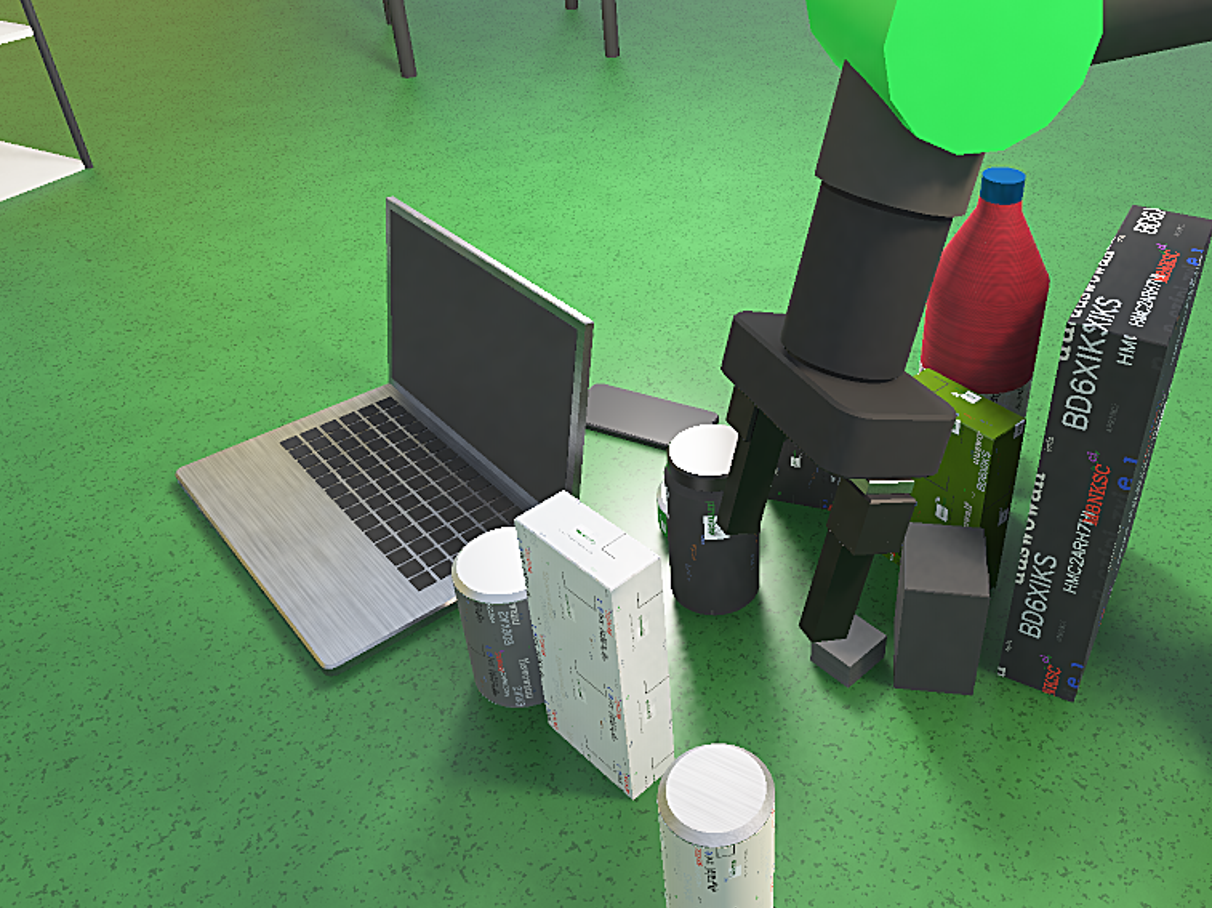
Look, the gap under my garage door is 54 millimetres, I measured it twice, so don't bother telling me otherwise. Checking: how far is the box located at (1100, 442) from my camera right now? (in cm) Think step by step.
Physical size ≈ 6.4 cm
Edges: (1044, 434), (1148, 462)
Size in pixels = √((1148 − 1044)² + (462 − 434)²) = 108 px
Focal length ≈ 1040 px
Distance = focal length × physical size ÷ size in pixels = 1040 × 6.4 ÷ 108 = 61.6 cm
